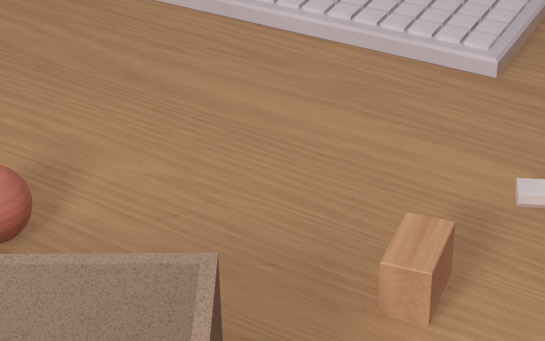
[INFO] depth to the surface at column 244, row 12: 787 mm.
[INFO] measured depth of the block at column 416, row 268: 512 mm.
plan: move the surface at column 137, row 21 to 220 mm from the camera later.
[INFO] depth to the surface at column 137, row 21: 796 mm.
